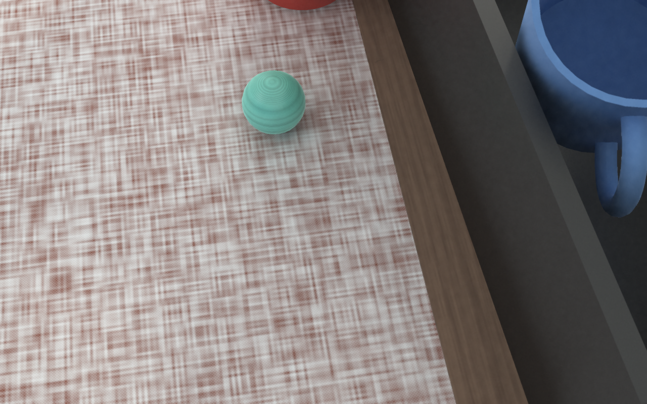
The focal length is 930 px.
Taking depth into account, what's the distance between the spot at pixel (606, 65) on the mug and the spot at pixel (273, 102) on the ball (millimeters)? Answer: 169mm
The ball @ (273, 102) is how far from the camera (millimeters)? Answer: 489mm
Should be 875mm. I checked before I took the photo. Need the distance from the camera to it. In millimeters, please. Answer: 875mm
